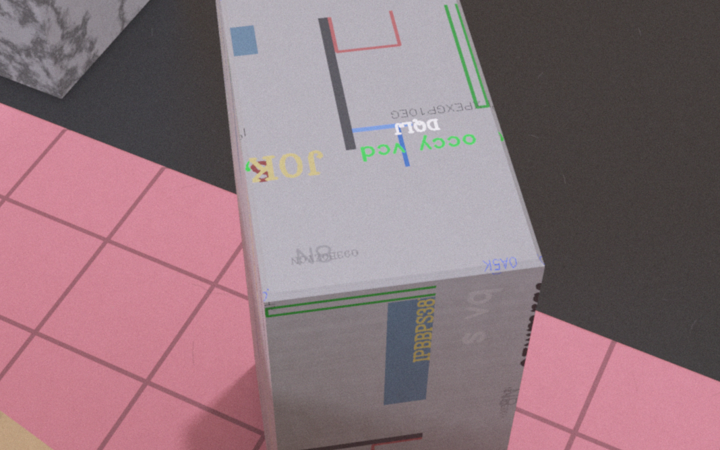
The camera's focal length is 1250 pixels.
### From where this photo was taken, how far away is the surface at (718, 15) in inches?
The camera is 64.6 inches from the surface at (718, 15).

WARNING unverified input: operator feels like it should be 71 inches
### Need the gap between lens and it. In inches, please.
Roughly 64.6 inches.

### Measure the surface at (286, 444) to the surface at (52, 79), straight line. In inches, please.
Just about 54.3 inches.

